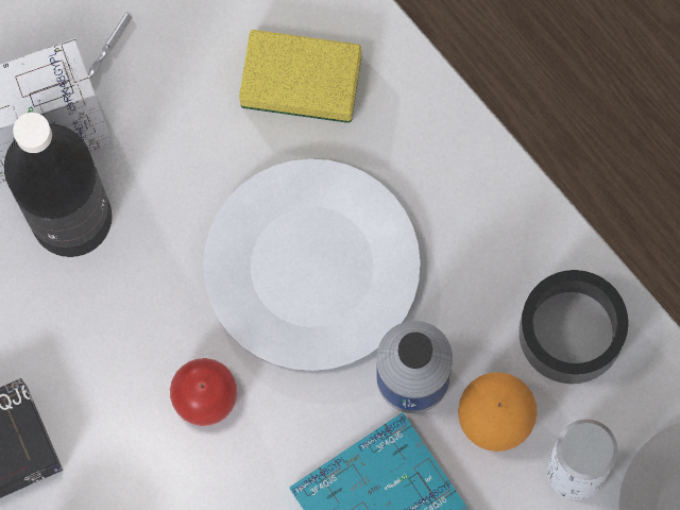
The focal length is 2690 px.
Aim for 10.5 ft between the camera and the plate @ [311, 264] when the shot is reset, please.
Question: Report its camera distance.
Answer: The z-distance from the camera to the plate @ [311, 264] is 8.1 ft.

